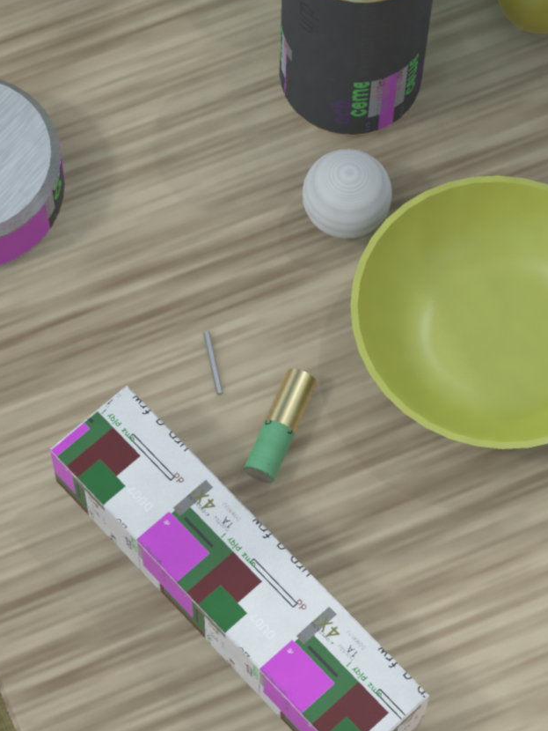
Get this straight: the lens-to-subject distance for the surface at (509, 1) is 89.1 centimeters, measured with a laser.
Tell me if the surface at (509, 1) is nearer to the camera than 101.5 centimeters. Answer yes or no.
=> yes
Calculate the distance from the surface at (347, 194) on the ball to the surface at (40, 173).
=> ~11.1 centimeters
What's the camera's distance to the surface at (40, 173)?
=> ~85.3 centimeters
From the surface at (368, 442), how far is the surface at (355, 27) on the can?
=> ~14.6 centimeters
